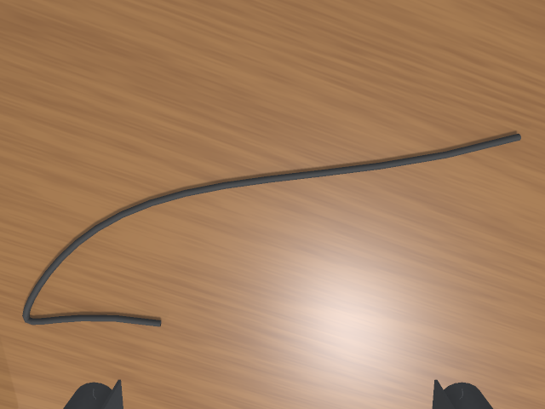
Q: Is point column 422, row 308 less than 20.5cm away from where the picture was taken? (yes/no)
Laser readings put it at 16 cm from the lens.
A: yes
